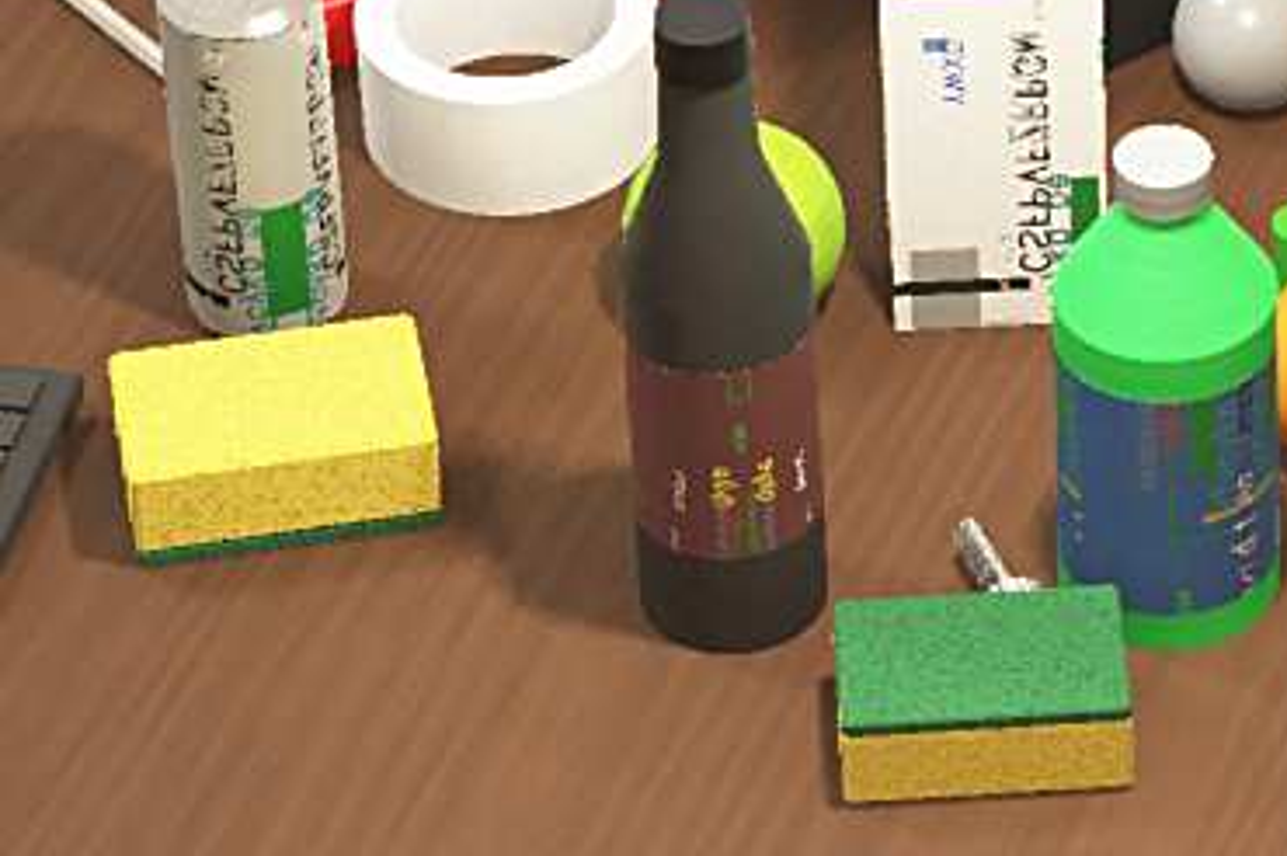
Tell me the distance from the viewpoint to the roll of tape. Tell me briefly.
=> Approximately 9.1 feet.
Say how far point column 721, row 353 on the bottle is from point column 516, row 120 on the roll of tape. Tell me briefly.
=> Around 0.8 feet, point to point.
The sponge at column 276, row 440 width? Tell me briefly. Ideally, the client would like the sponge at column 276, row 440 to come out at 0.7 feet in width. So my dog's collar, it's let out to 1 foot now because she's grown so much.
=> 0.3 feet, roughly.
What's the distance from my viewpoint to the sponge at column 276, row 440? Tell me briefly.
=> I'd estimate 8.7 feet.
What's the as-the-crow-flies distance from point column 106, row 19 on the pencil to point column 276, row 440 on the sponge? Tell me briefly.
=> Just about 0.9 feet.
